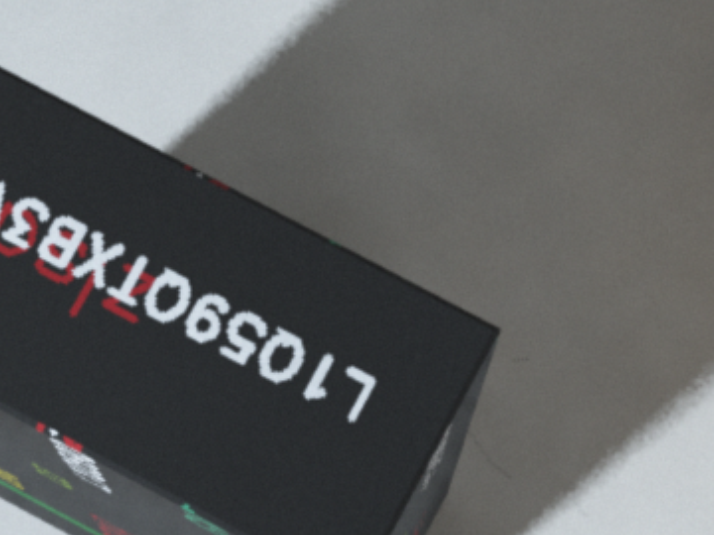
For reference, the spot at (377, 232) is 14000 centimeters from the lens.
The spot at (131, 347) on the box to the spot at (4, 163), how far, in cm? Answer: ~2.9 centimeters
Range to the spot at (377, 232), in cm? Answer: That 14000 centimeters doesn't fit this picture. I'd estimate 49.4 centimeters.
